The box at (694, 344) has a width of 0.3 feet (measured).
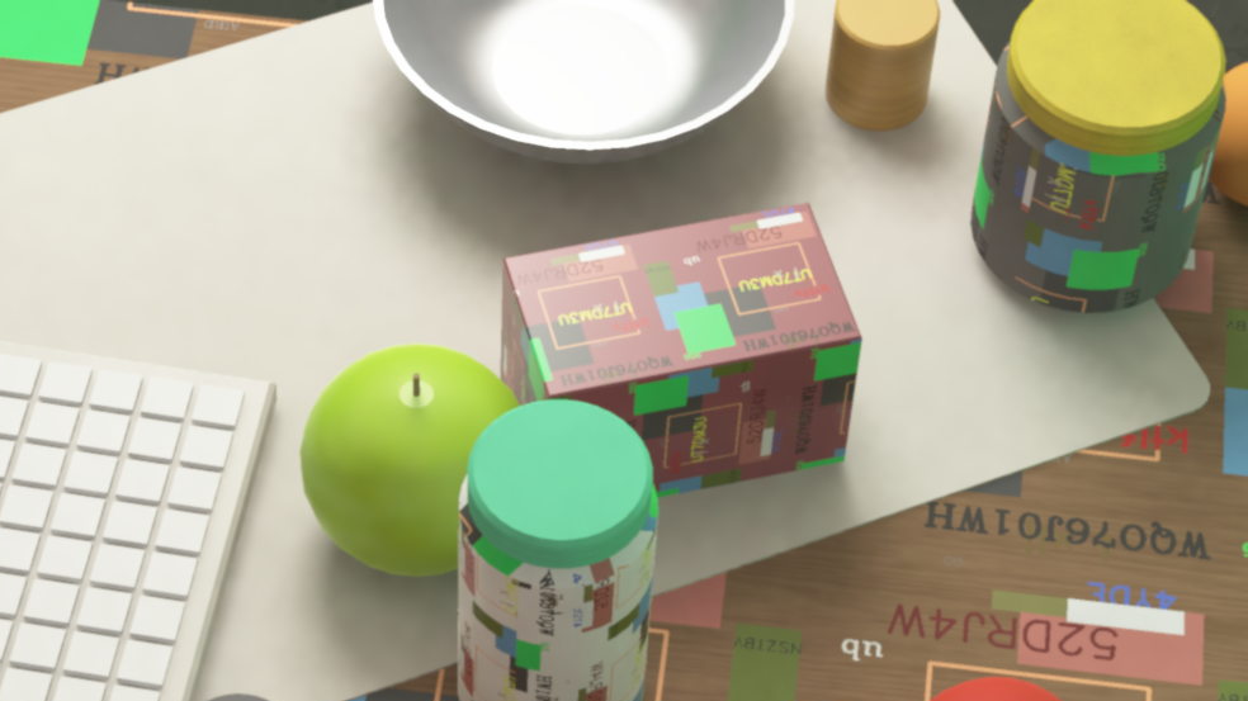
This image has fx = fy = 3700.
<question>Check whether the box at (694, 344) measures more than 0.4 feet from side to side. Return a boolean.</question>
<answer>false</answer>
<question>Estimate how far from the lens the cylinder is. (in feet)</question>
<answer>about 3.4 feet</answer>
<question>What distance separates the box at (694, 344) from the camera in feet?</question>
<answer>about 3.1 feet</answer>
